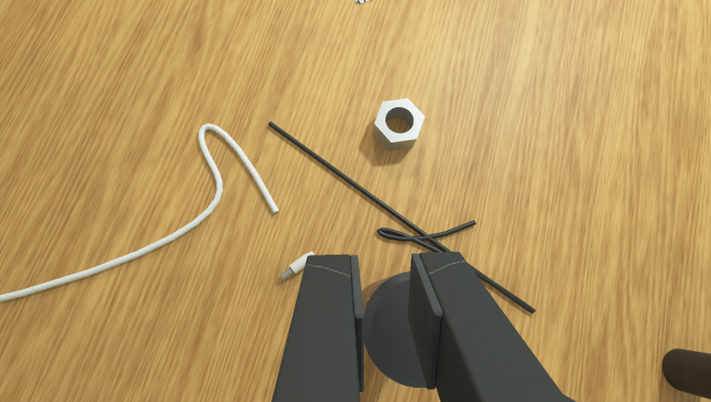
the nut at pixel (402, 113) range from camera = 338 mm
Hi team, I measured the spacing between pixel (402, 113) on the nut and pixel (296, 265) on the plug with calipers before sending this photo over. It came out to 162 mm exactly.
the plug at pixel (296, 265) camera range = 305 mm
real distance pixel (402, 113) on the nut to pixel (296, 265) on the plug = 162 mm
